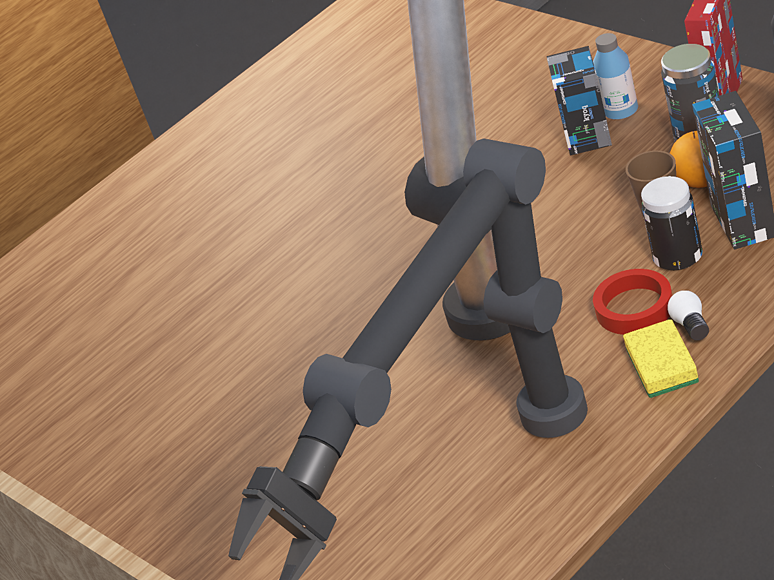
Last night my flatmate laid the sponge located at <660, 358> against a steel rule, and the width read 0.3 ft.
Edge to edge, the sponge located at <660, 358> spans 0.3 ft.
